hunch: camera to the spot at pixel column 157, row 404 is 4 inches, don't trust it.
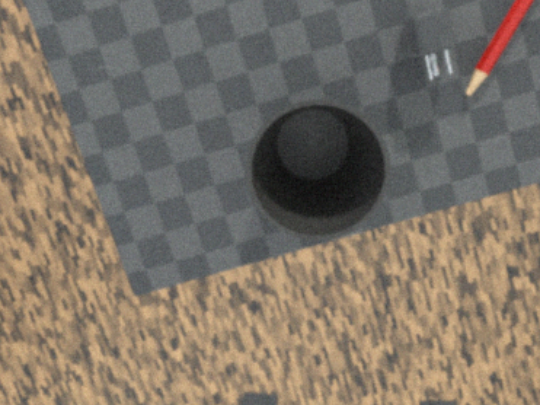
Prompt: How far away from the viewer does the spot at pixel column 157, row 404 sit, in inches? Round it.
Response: 58 inches

